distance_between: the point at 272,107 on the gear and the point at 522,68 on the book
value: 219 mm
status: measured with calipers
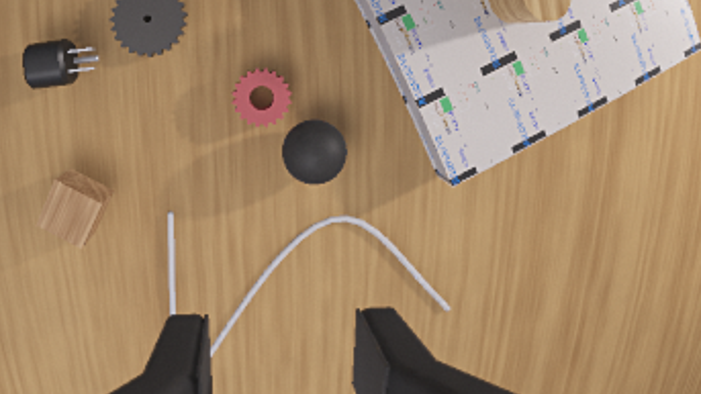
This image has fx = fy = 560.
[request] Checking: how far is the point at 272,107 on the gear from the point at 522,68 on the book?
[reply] 219 mm.
